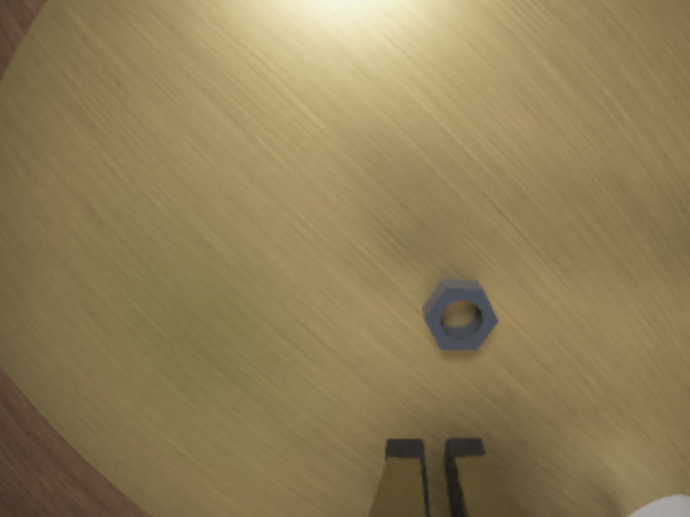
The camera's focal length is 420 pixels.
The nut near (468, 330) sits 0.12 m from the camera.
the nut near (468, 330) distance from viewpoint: 0.12 m
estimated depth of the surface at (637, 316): 0.117 m
